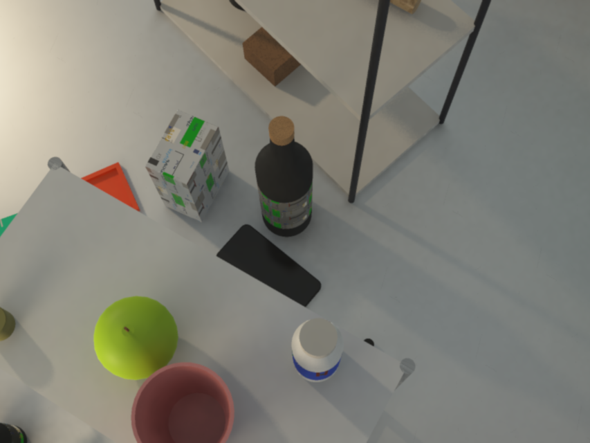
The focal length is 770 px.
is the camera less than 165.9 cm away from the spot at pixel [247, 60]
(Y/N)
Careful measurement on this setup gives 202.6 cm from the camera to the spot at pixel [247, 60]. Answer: N
